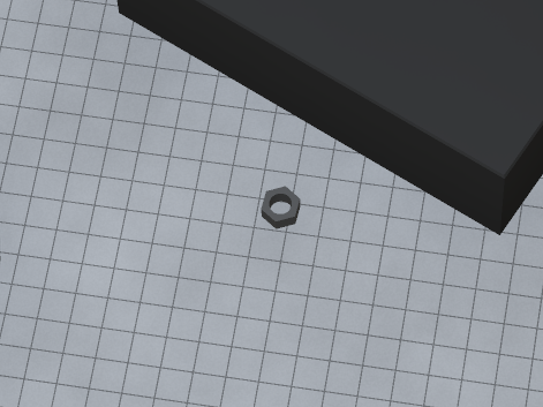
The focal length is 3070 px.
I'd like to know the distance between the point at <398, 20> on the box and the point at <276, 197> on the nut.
80 millimeters or so.
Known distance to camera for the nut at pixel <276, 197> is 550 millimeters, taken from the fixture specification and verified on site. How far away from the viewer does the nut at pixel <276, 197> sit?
It's 550 millimeters.
